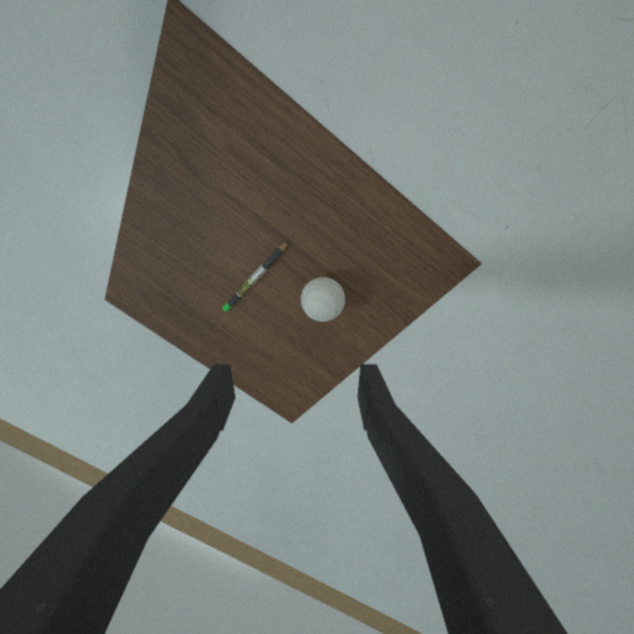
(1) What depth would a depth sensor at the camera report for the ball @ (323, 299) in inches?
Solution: 9.2
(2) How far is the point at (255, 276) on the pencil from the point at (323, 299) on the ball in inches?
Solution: 3.4
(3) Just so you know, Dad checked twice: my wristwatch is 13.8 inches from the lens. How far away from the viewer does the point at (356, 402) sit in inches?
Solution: 13.5
